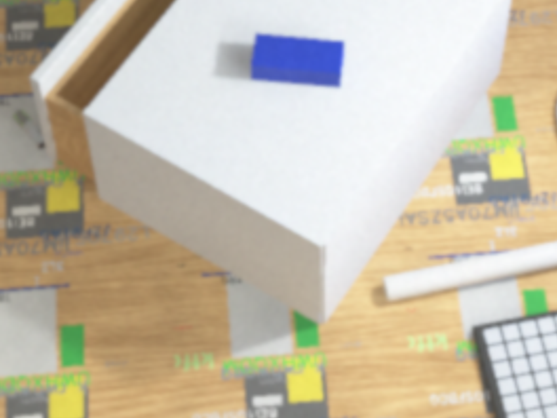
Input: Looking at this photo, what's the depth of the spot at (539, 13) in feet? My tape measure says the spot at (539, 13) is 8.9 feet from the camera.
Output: 8.9
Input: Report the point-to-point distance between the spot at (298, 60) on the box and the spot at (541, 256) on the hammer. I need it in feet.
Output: 1.4
